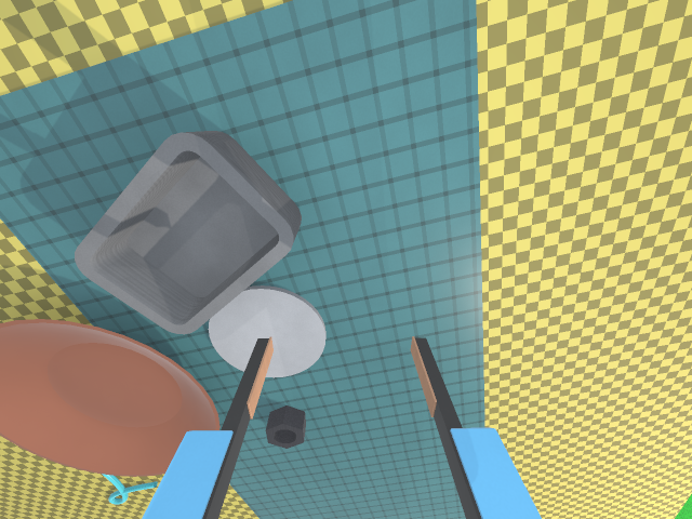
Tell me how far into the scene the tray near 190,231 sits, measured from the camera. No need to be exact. Roughly 0.17 m
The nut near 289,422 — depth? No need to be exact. Roughly 0.23 m
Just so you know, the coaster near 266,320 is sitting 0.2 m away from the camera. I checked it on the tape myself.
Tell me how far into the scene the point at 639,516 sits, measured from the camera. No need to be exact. Roughly 0.37 m
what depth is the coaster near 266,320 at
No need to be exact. 0.2 m
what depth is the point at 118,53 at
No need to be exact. Roughly 0.13 m
